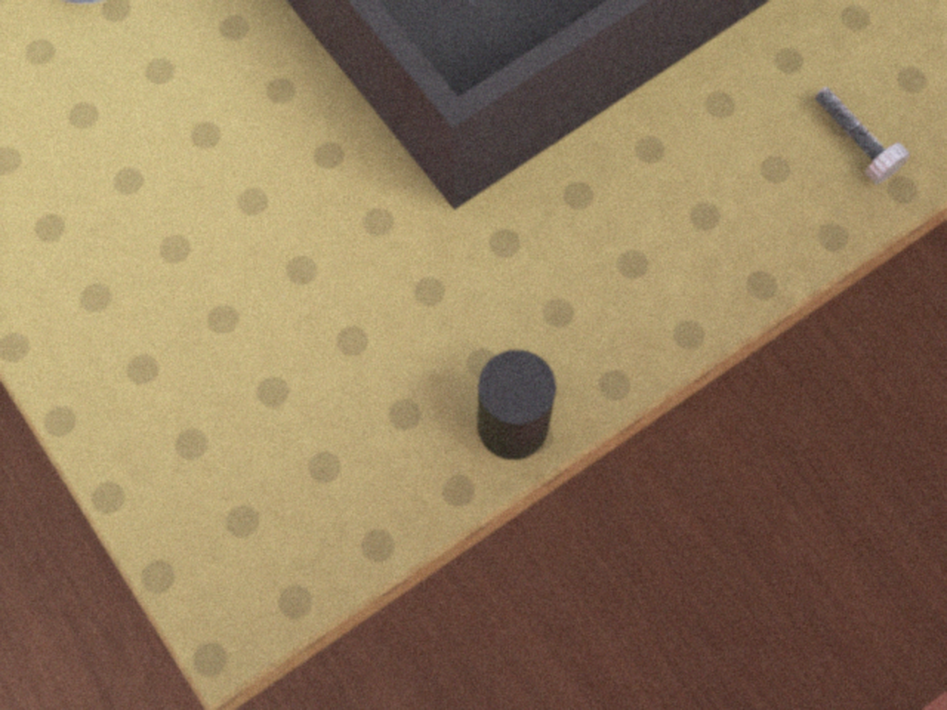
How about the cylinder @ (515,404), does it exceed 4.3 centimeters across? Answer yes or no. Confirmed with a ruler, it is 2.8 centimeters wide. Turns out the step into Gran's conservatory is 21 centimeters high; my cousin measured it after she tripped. no
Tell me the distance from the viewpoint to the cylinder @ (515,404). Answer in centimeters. 54.1 centimeters
